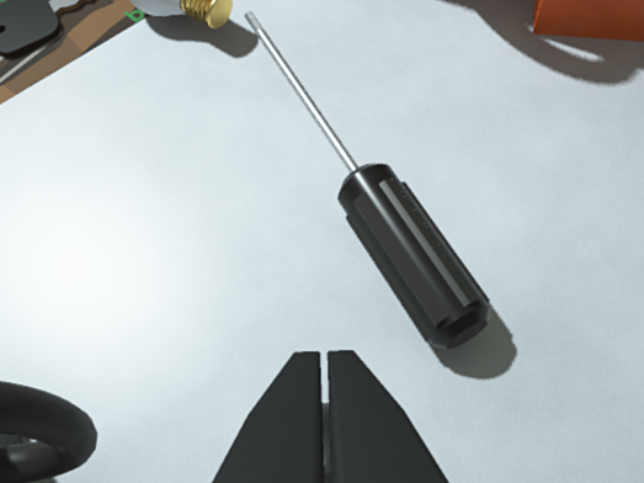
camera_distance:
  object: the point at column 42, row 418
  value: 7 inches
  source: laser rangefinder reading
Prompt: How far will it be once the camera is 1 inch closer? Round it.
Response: 6 inches

